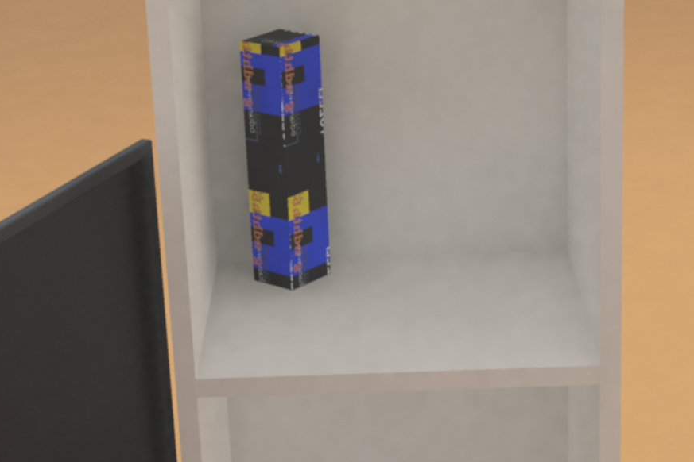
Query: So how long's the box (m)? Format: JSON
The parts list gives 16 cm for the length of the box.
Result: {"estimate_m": 0.16}
